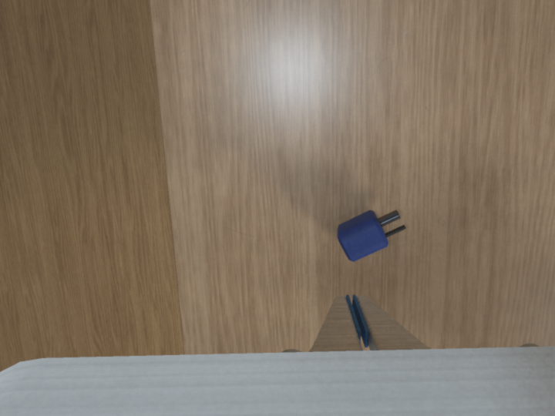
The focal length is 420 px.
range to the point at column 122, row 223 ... 127 centimetres
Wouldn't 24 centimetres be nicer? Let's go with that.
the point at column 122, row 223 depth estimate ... 127 centimetres
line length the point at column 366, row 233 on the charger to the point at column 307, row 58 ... 14 centimetres
